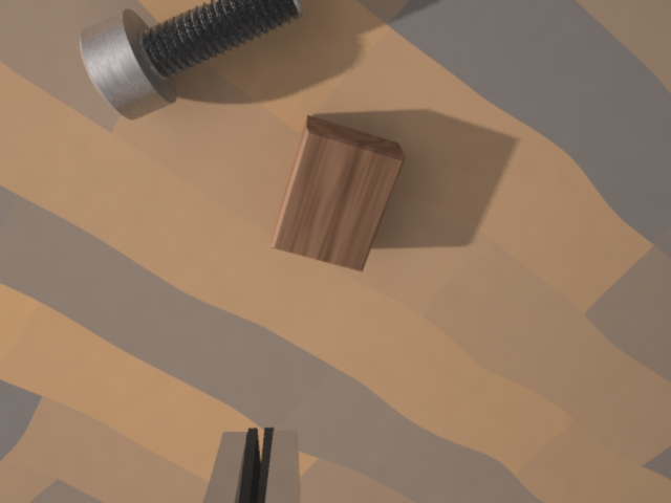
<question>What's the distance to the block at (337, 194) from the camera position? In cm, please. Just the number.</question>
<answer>15.4</answer>
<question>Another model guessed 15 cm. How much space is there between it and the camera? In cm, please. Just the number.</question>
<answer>15.4</answer>
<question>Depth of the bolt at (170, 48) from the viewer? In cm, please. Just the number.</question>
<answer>13.7</answer>
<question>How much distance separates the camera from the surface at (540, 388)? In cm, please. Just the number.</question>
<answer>20.2</answer>
